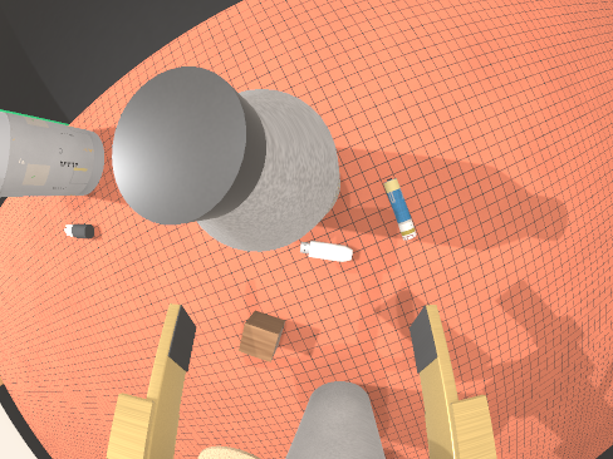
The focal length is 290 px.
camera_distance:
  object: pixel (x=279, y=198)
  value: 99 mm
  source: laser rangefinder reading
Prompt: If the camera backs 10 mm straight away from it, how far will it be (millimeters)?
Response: 109

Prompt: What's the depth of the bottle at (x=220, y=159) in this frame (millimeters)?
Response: 62

